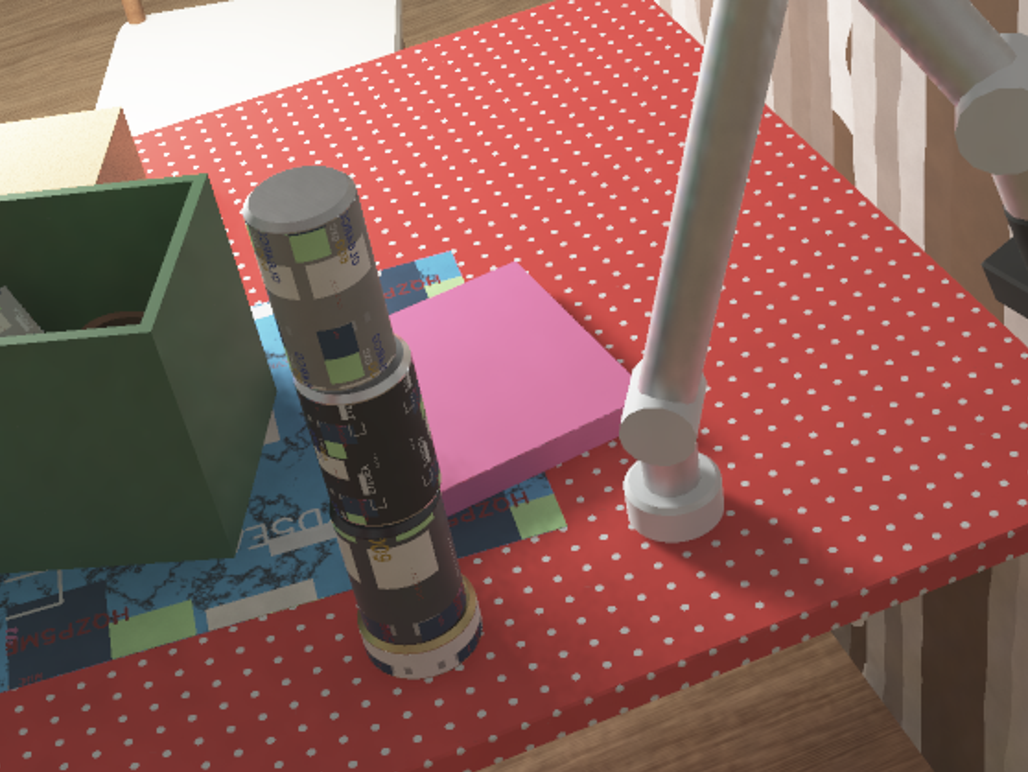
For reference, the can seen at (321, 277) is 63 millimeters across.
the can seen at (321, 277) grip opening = 63 millimeters.
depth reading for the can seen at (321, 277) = 940 millimeters.
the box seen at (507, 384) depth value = 1340 millimeters.
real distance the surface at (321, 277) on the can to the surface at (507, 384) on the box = 418 millimeters.
